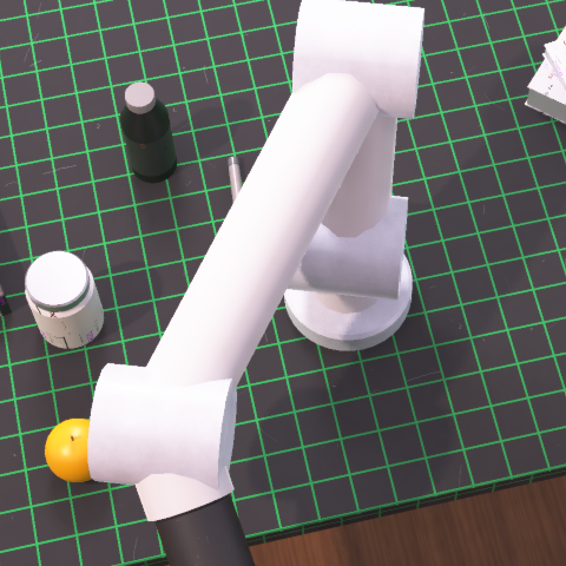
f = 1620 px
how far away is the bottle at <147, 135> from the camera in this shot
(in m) 1.68 meters.
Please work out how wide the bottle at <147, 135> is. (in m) 0.05 meters.
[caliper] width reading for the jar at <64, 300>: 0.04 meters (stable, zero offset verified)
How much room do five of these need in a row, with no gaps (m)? 0.2 meters.
